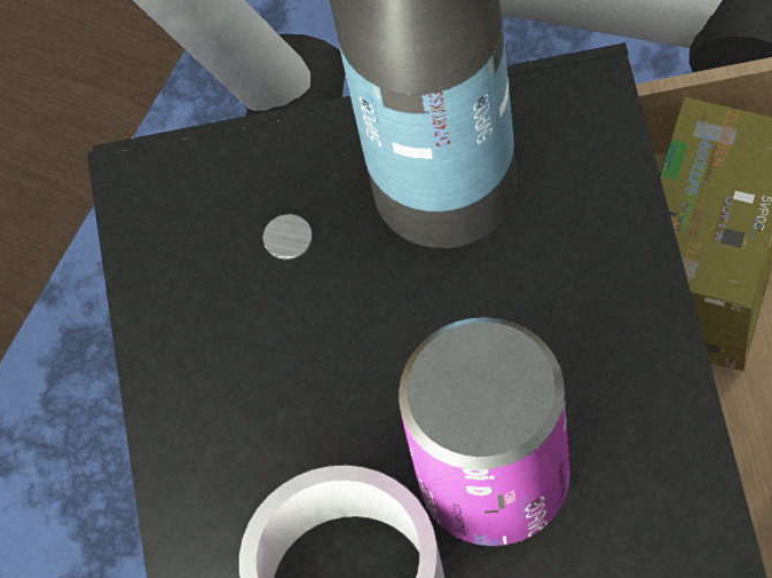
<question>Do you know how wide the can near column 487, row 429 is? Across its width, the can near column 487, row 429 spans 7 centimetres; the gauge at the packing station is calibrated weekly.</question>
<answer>7 centimetres</answer>
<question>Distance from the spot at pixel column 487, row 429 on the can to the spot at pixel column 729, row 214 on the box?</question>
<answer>24.1 centimetres</answer>
